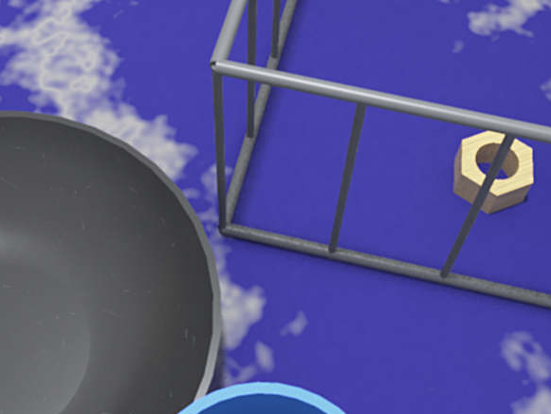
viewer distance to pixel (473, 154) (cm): 38.6
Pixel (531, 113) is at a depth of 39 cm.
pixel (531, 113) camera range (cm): 39
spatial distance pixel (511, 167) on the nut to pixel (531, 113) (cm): 3.9
